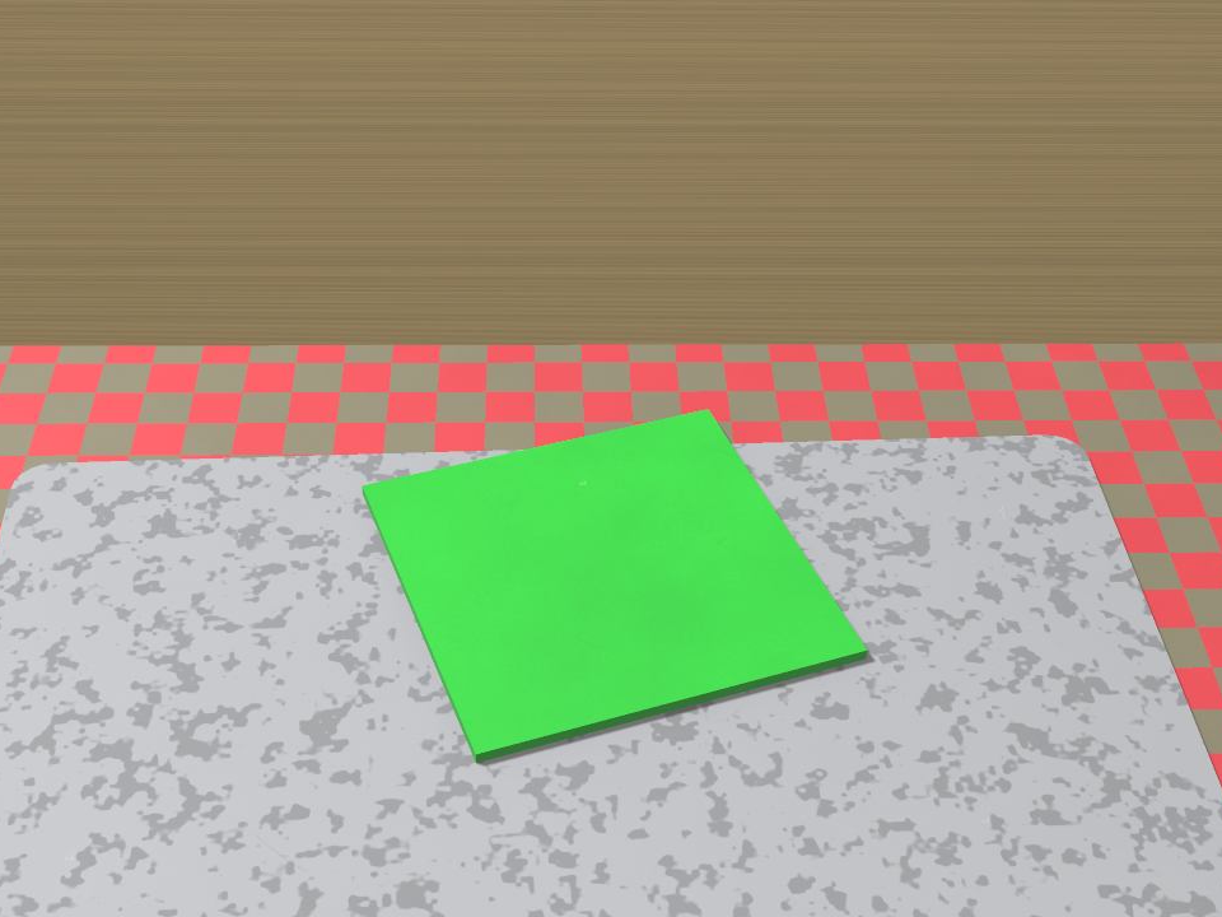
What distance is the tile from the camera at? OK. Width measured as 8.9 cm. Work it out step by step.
Real span = 8.9 cm (as stated)
Edges: (417, 624), (784, 526)
Span in the image = √((784 − 417)² + (624 − 526)²) = 380 px
Focal length ≈ 1930 px
Depth = focal length × real span / span in the image = 1930 × 8.9 / 380 = 45.2 cm
